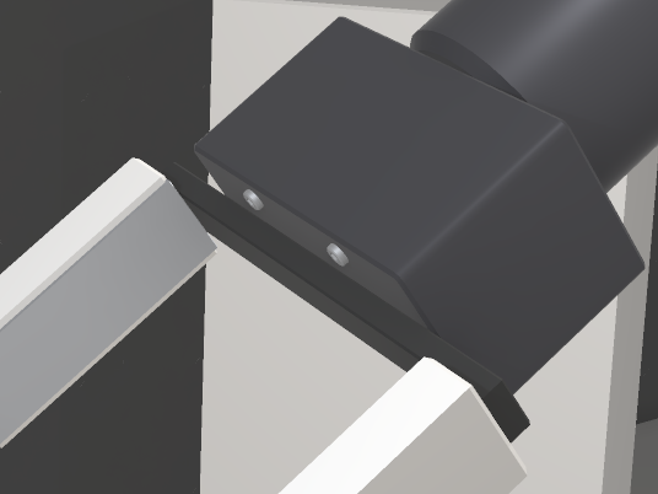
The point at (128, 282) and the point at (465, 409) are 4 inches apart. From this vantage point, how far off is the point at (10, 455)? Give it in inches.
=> 109
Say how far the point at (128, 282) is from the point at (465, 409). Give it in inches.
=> 4
